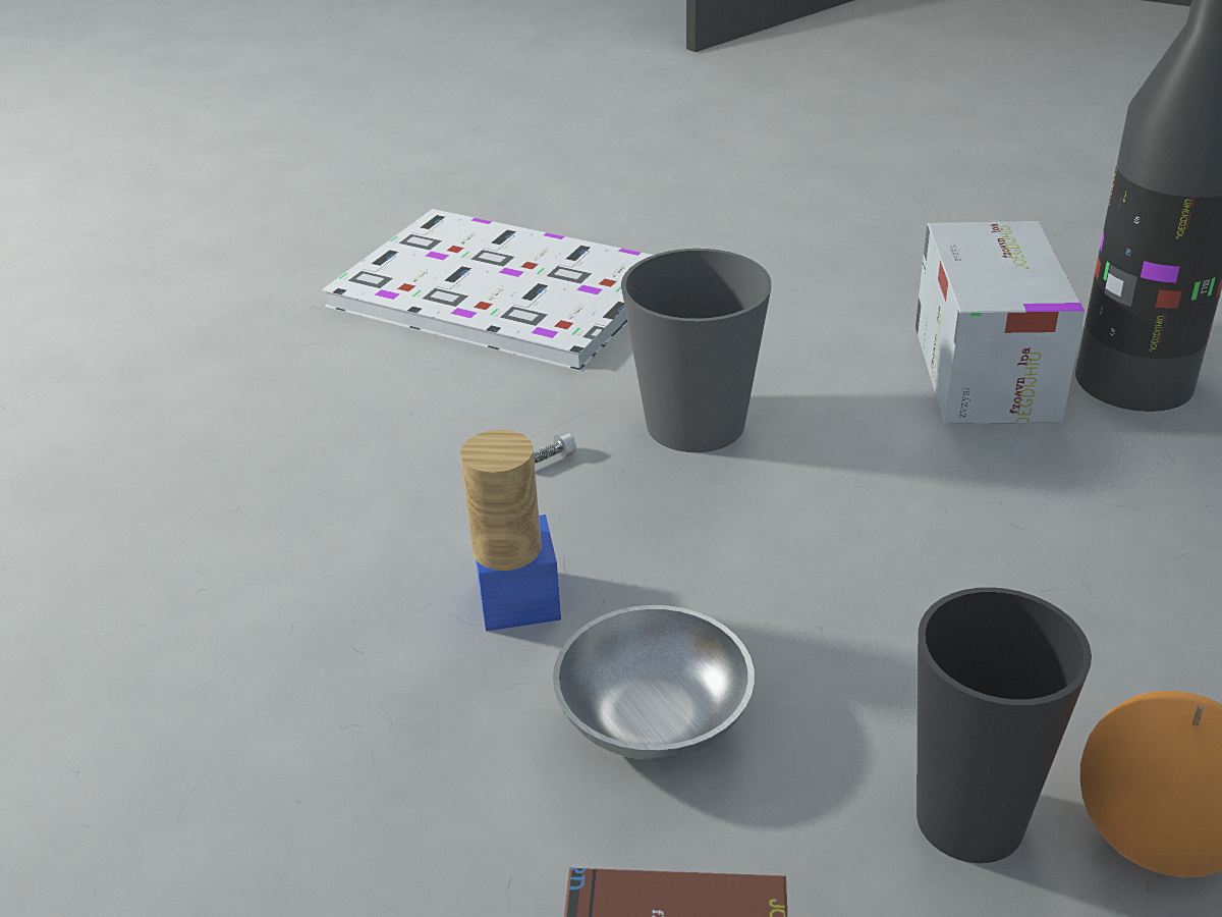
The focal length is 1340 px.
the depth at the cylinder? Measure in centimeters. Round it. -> Looks like 67 cm.
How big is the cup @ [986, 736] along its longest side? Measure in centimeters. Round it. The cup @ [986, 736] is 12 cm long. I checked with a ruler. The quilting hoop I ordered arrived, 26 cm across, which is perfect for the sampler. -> 12 cm end to end.
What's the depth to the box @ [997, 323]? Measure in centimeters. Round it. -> The depth is 81 cm.
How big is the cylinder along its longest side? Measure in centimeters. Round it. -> It's 7 cm long.
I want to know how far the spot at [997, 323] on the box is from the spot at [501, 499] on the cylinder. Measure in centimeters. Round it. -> Straight line: 34 cm.
